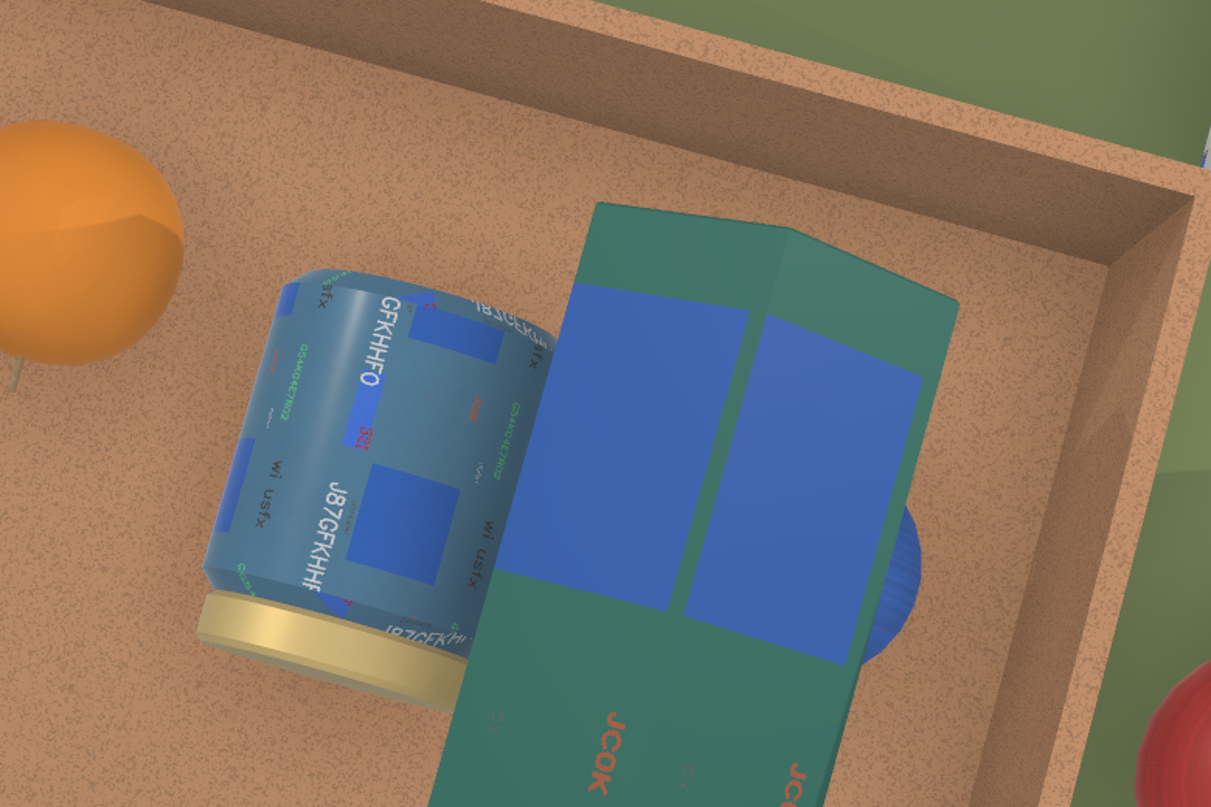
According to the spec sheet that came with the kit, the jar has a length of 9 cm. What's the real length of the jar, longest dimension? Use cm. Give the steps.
Real size = 9.0 cm, as given
Answer: 9.0 cm
